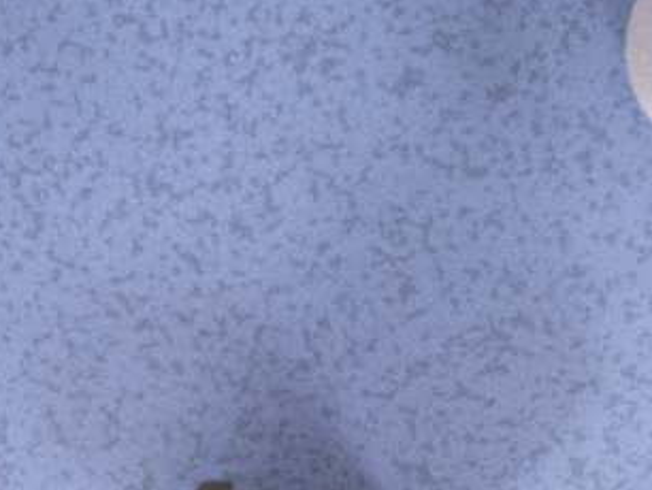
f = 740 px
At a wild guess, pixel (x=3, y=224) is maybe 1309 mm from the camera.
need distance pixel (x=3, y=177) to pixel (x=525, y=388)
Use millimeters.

About 185 mm.

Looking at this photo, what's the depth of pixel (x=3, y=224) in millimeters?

Somewhere near 261 mm.

